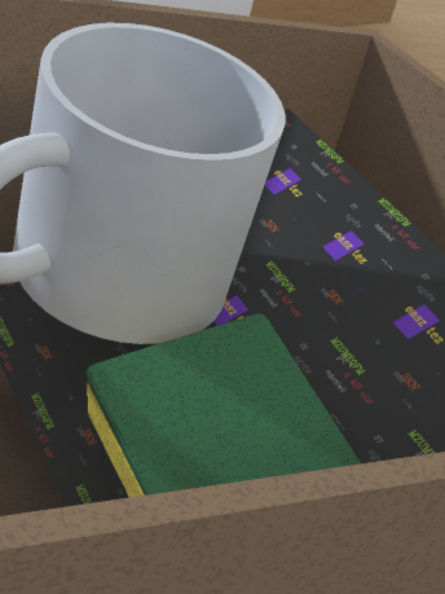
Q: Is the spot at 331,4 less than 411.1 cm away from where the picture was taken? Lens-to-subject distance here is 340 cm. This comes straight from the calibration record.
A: Yes.
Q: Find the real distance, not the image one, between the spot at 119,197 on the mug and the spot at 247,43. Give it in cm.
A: 13.7
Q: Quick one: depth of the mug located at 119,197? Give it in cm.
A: 22.9
